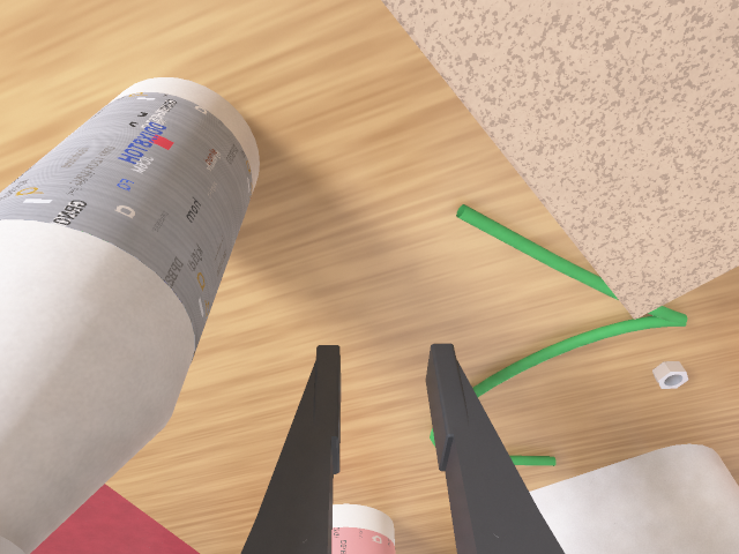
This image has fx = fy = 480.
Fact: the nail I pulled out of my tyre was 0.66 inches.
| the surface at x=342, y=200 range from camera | 7.1 inches |
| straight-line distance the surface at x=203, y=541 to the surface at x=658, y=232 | 14.5 inches |
